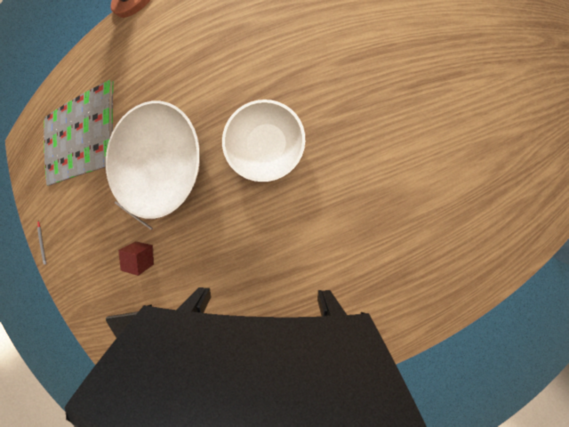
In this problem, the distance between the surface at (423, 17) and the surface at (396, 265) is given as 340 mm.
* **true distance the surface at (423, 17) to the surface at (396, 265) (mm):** 340
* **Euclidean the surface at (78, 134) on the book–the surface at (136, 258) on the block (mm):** 211
